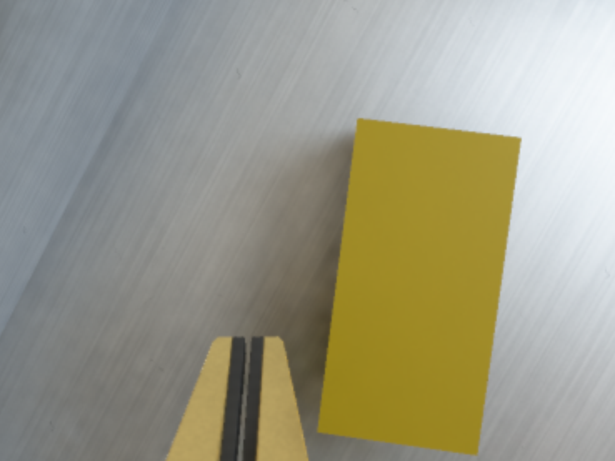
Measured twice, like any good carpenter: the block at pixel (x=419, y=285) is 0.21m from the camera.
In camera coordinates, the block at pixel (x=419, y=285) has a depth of 0.21m.
